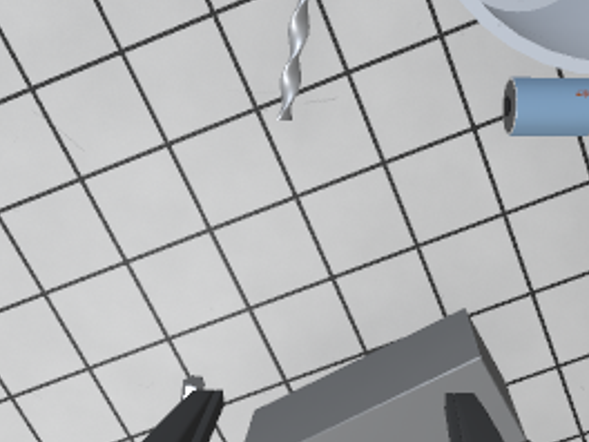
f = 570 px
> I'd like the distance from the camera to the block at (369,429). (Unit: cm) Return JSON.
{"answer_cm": 21.2}
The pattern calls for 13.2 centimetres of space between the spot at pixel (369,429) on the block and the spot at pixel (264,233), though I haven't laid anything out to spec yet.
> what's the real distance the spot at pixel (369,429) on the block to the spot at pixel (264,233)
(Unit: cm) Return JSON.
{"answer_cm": 8.4}
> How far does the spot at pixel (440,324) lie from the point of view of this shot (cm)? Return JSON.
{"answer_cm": 23.1}
